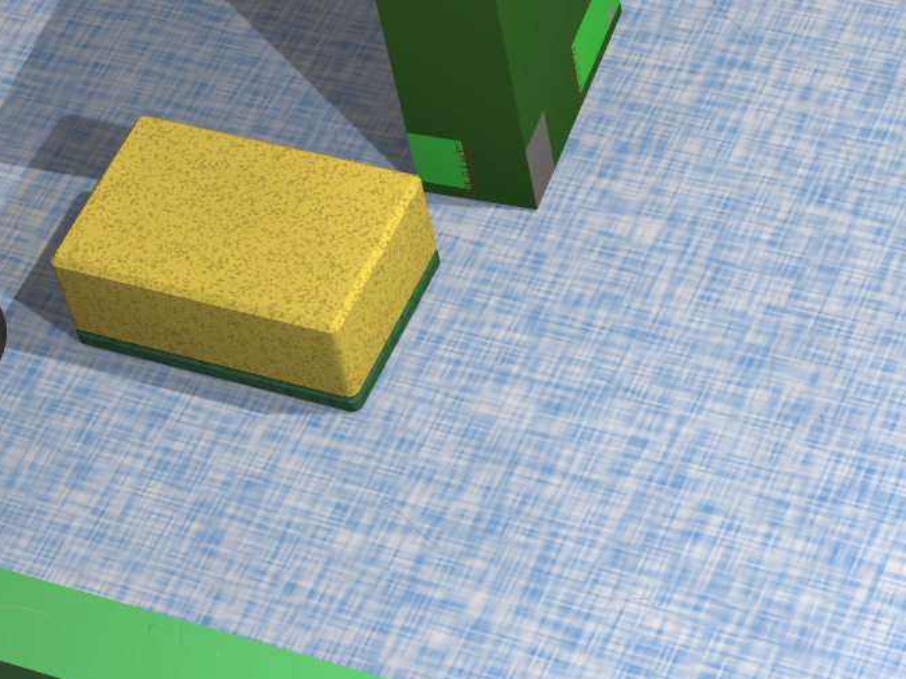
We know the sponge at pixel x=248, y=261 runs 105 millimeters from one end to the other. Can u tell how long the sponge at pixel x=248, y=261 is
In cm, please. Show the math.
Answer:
Real span = 10.5 cm, as given
There's nothing to calculate: the length is 10.5 cm.
